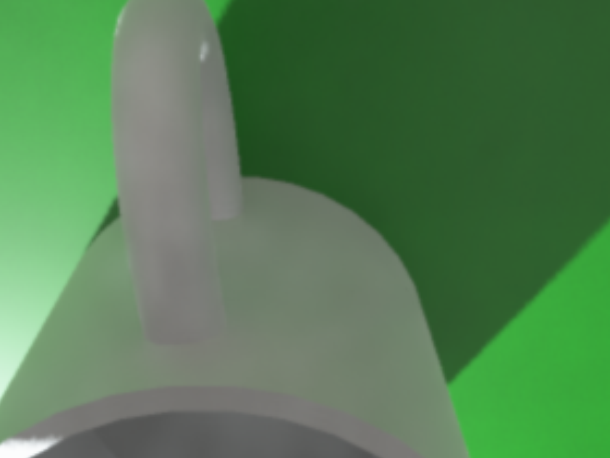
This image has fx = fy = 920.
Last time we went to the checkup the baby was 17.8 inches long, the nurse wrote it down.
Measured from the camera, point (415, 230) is 6.7 inches away.
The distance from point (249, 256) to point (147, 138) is 1.4 inches.
